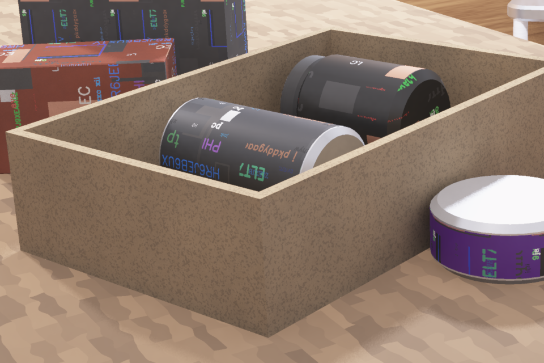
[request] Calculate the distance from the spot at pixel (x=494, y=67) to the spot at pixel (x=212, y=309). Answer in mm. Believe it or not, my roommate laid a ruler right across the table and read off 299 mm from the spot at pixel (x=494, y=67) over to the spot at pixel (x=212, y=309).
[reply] 299 mm
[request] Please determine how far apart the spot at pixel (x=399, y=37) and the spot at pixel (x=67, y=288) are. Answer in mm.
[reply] approx. 327 mm
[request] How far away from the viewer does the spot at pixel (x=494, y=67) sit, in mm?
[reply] approx. 876 mm
